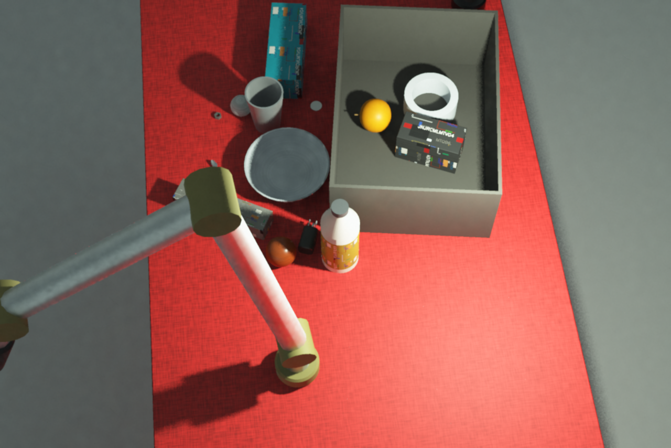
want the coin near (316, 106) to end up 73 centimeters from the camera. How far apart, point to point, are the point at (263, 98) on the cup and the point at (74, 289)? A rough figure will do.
Around 81 centimeters.
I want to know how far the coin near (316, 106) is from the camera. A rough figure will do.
It's roughly 210 centimeters from the lens.
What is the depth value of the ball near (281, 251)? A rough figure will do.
189 centimeters from the camera.
